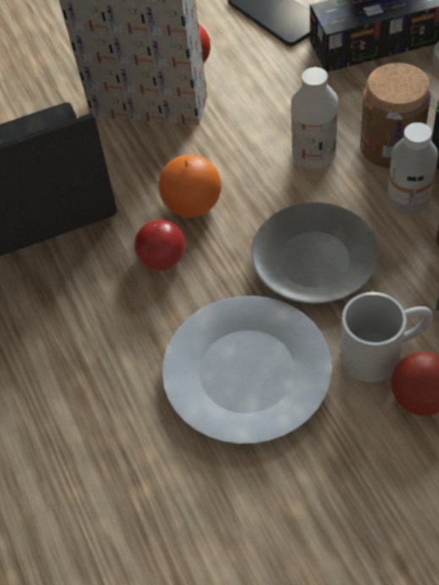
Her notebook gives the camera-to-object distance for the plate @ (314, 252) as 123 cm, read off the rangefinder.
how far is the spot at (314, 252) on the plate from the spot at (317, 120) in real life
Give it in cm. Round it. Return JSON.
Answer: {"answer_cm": 18}
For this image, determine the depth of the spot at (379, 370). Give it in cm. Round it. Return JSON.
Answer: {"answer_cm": 109}
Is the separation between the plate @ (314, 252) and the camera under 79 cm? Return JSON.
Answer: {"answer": false}
